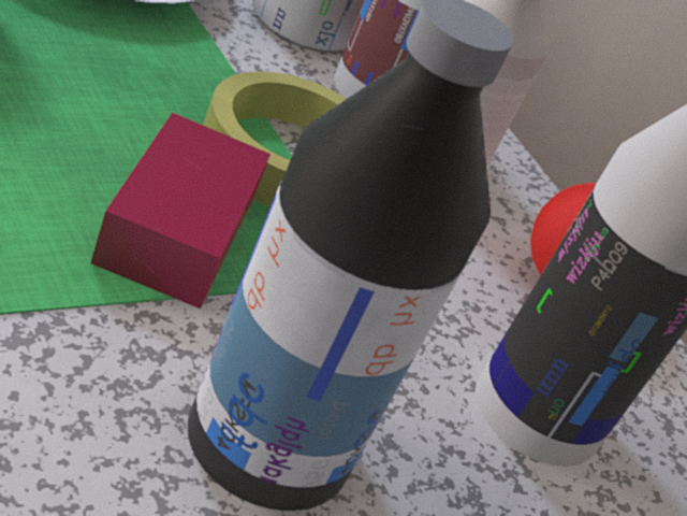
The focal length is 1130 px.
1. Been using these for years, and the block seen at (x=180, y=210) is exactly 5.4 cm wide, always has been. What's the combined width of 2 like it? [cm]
10.8
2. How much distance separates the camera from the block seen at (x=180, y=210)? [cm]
49.8
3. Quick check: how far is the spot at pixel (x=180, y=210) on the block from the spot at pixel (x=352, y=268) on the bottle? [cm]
15.9
